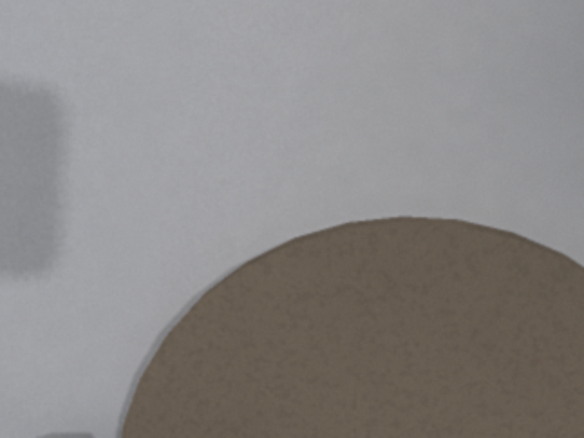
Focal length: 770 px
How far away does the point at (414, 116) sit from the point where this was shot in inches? Around 4.4 in.
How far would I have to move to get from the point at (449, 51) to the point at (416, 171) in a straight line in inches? Around 0.7 in.
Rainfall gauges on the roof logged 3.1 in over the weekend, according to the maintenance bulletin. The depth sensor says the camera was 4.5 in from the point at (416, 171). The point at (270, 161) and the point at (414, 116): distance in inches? Around 0.9 in.
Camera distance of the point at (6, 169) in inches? Around 4.9 in.
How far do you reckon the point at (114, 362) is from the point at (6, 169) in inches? Around 1.4 in.
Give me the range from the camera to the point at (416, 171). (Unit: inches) 4.5 in.
